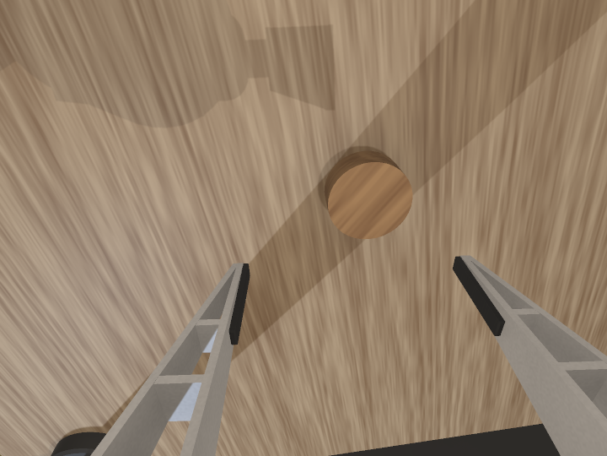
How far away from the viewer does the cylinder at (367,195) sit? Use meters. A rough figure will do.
0.23 m
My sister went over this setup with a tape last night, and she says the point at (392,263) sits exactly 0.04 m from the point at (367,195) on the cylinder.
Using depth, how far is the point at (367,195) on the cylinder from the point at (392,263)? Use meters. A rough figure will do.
0.04 m
